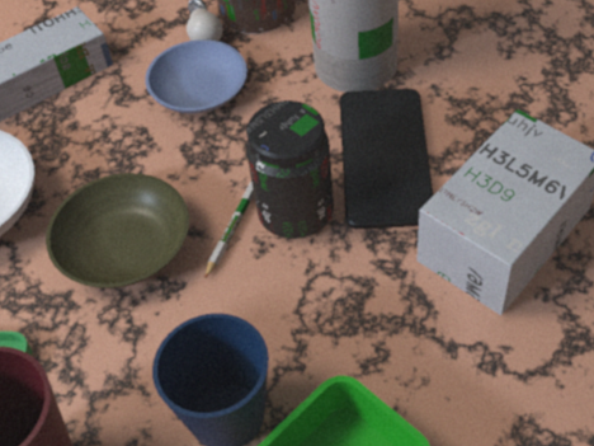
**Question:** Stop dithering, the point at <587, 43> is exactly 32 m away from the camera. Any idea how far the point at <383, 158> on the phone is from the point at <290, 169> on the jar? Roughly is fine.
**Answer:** 5 inches

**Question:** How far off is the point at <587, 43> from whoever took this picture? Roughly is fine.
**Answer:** Roughly 32 inches. The 32 m figure must have the wrong number or unit.

